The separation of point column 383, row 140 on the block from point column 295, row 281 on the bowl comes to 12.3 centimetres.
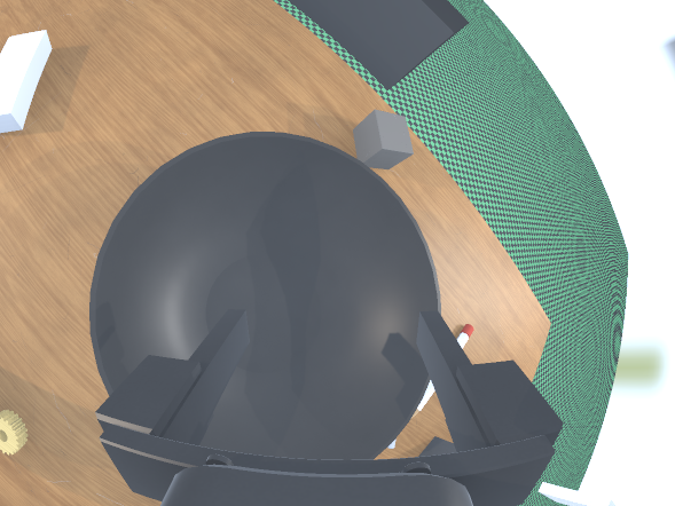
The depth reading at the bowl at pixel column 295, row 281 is 21.2 centimetres.
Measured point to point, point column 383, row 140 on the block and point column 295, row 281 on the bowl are 12.3 centimetres apart.
